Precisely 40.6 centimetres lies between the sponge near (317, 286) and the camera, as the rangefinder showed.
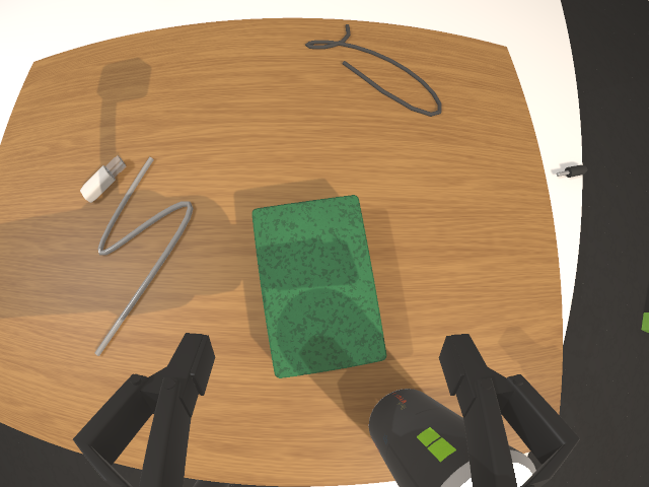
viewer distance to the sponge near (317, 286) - 40.6 centimetres
